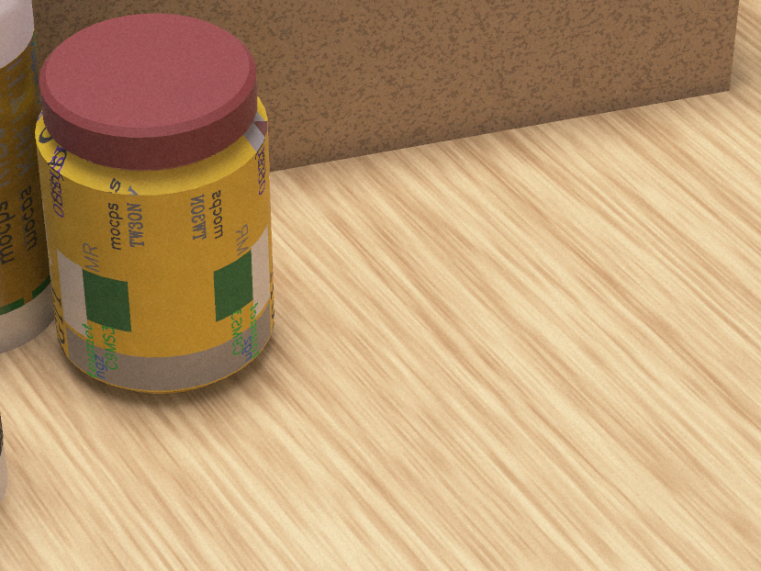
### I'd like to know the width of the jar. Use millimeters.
66

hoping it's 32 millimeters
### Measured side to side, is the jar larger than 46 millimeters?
yes

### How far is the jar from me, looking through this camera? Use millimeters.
695

